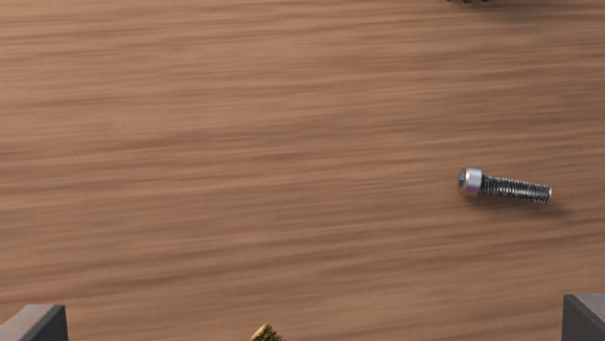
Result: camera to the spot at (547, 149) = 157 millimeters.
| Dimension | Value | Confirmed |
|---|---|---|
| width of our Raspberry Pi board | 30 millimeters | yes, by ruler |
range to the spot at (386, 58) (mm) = 164
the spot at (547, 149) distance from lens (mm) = 157
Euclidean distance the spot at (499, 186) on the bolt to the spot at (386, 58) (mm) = 45
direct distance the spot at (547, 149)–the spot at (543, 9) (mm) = 46
